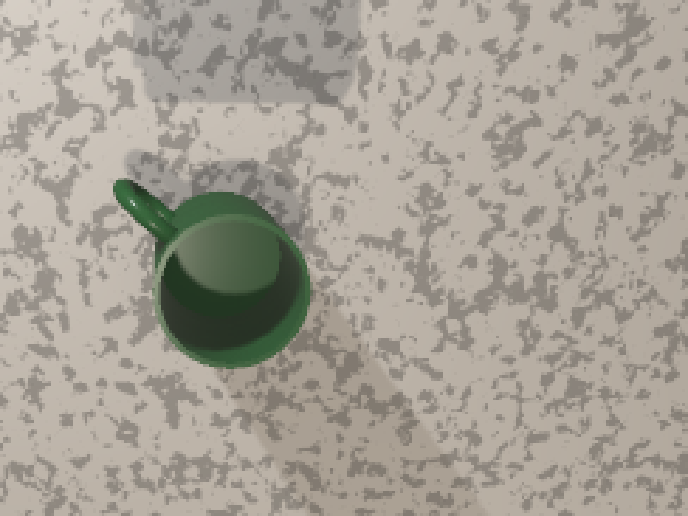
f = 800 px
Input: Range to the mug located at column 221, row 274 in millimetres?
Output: 470 millimetres
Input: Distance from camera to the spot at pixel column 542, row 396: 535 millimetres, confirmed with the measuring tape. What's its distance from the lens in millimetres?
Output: 535 millimetres
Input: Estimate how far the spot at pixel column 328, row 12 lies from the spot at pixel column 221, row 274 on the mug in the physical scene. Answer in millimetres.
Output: 153 millimetres
